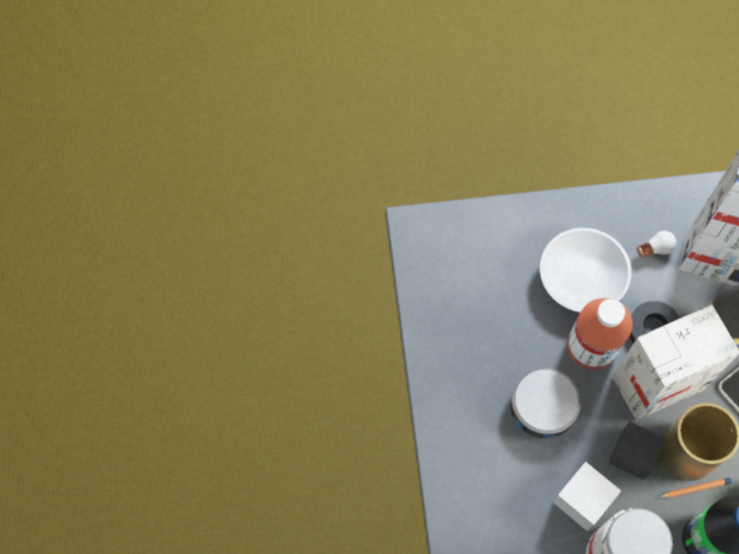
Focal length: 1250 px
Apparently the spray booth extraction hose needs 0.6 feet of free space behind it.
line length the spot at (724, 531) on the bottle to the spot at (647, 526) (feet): 0.3
